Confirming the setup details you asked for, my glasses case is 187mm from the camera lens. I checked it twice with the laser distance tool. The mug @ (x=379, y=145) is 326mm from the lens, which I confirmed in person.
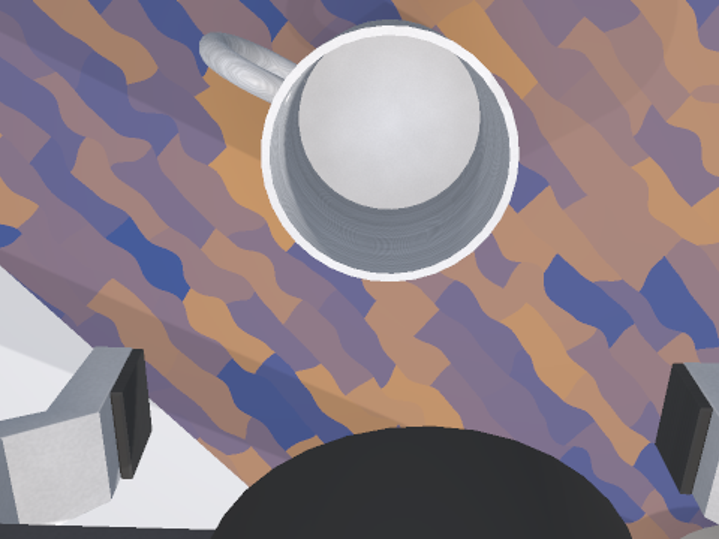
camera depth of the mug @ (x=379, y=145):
326mm
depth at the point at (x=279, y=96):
239mm
